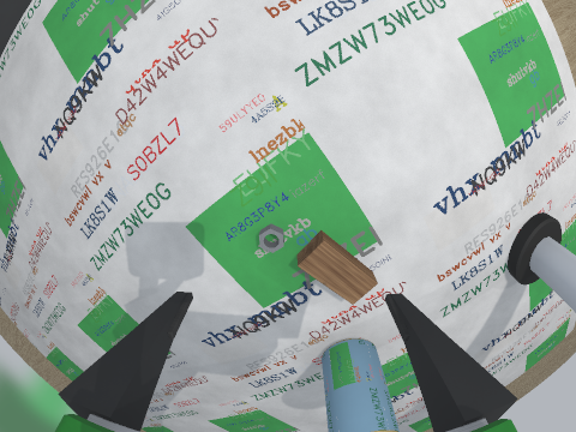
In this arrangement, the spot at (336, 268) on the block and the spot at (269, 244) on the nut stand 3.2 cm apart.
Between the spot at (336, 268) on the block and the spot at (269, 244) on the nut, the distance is 3.2 cm.
